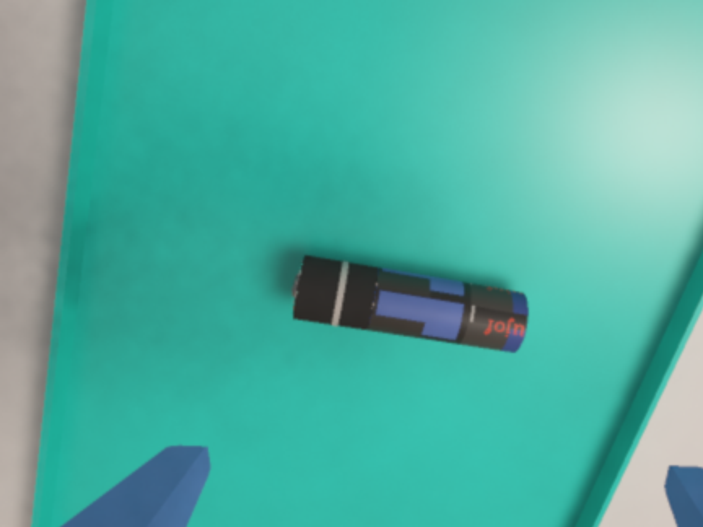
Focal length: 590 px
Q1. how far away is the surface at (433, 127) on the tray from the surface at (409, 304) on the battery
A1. 4.9 centimetres

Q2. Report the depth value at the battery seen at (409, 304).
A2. 15.9 centimetres

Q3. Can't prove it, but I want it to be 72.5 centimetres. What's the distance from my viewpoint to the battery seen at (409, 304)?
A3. 15.9 centimetres

